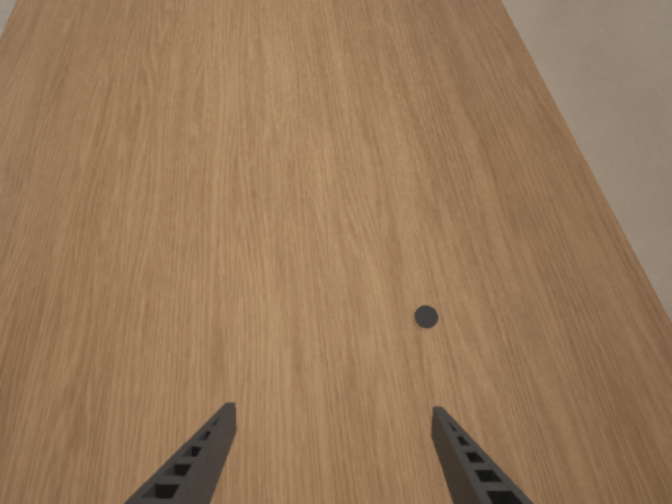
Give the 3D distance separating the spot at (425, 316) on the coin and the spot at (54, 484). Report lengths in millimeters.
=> 352 millimeters.
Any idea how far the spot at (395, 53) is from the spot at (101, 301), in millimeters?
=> 475 millimeters.
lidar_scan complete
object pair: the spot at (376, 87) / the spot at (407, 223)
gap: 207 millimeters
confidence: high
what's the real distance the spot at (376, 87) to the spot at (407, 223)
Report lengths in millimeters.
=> 207 millimeters.
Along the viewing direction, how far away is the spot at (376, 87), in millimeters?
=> 474 millimeters.
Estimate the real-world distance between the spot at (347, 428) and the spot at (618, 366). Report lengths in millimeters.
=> 237 millimeters.
